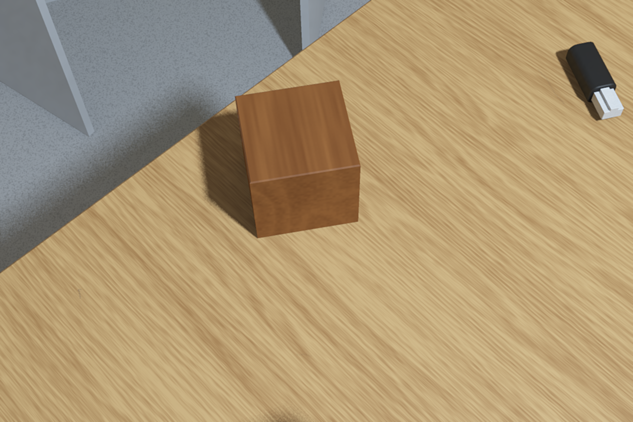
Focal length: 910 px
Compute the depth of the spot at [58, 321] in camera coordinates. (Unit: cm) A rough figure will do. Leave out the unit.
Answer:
46
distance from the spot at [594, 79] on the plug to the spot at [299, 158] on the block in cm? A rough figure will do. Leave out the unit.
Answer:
19
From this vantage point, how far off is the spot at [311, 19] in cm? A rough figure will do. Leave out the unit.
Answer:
162
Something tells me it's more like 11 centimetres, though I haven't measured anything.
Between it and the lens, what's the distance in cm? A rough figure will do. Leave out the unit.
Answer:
162
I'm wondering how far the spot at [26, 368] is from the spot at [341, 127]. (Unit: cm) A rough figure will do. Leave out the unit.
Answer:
20
